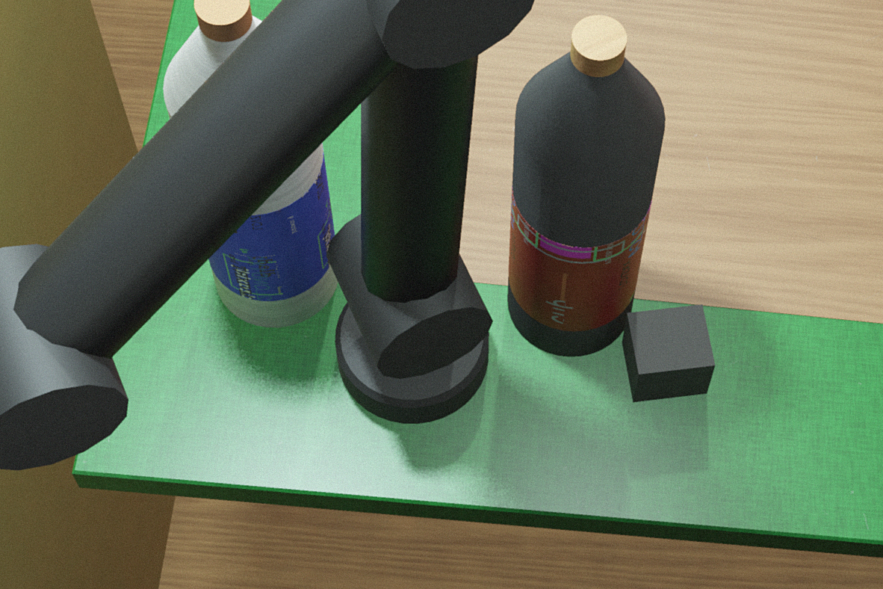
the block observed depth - 45 in
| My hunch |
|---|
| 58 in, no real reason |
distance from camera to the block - 45 in
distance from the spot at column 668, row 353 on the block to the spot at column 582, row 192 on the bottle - 7 in
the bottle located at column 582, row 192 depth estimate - 40 in
